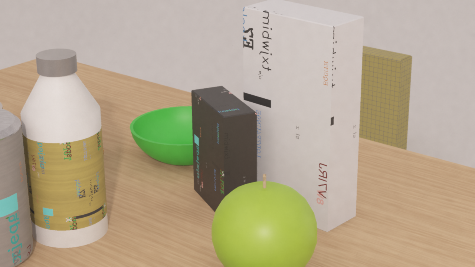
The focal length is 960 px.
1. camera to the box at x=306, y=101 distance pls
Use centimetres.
73.8
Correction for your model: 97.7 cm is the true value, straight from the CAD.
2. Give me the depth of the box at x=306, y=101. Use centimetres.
97.7
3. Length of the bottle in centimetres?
20.4
